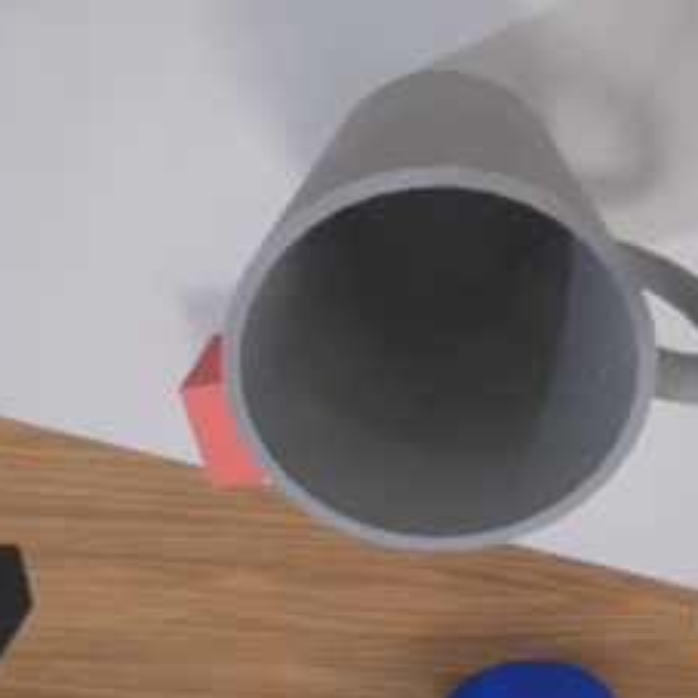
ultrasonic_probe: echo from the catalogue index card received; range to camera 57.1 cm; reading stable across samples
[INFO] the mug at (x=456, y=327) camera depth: 21 cm
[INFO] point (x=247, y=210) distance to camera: 22.8 cm
